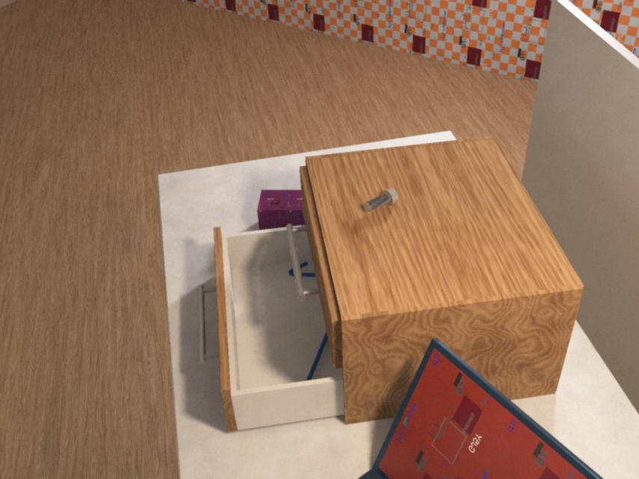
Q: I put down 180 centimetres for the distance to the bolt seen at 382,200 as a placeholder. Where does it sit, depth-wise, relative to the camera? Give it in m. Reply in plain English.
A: The camera is 1.082 meters from the bolt seen at 382,200.
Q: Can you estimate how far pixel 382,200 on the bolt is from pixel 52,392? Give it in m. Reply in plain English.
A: Looks like 1.421 meters.
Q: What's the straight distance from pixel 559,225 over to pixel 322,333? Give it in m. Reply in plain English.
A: It comes to 0.741 meters.
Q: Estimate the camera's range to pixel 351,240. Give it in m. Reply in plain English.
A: About 1.04 meters.
